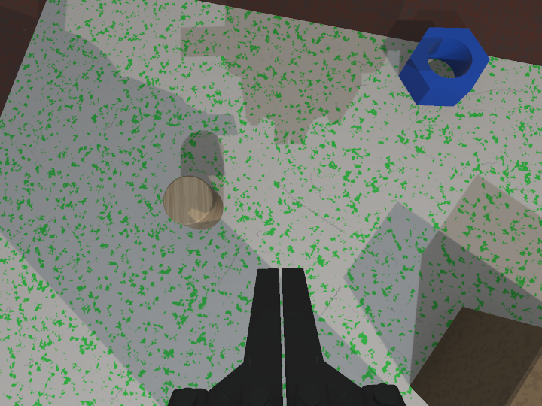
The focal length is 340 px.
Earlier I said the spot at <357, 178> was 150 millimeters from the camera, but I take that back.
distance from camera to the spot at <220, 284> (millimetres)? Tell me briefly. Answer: The spot at <220, 284> sits 197 millimeters from the camera.
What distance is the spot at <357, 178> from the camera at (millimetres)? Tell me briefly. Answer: The depth at the spot at <357, 178> is 203 millimeters.
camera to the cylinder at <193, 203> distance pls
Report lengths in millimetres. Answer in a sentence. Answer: The camera sees the cylinder at <193, 203> at a depth of 173 millimeters.
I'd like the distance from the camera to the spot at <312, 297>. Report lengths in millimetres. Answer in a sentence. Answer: In camera coordinates, the spot at <312, 297> has a depth of 193 millimeters.
